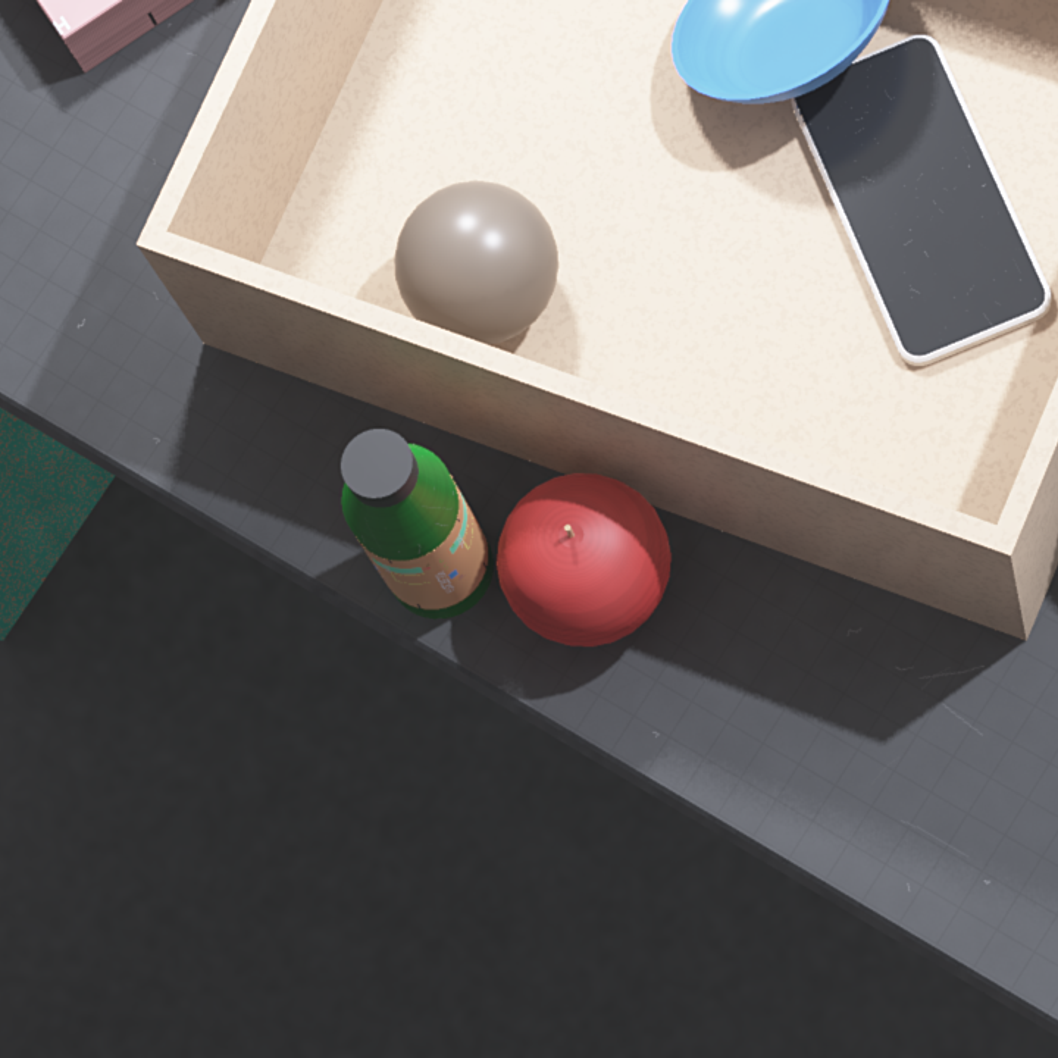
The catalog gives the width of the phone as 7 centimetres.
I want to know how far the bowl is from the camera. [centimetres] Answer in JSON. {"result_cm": 183}
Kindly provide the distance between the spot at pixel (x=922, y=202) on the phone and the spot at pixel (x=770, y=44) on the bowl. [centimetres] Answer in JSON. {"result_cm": 10}
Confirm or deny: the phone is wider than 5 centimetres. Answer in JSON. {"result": true}
